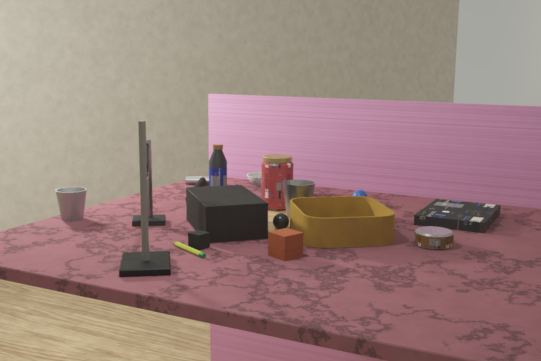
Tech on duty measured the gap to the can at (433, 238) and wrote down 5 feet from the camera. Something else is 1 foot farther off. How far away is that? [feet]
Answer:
6 feet.
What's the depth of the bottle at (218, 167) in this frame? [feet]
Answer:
About 6.6 feet.
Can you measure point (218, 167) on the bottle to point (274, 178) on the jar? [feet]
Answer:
About 0.7 feet.
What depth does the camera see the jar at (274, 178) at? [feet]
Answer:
About 6.1 feet.
